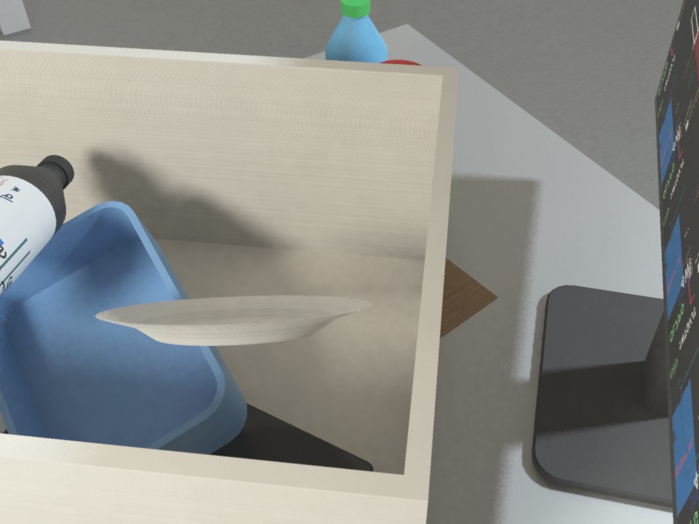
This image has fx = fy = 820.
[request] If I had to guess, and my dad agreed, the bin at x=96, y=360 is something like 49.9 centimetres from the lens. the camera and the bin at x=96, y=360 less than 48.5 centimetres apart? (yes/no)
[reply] No
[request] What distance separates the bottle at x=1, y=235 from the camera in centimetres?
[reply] 59.3 centimetres
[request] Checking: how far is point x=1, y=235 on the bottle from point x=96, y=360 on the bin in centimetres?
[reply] 15.1 centimetres
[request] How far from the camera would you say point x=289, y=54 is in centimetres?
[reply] 247 centimetres
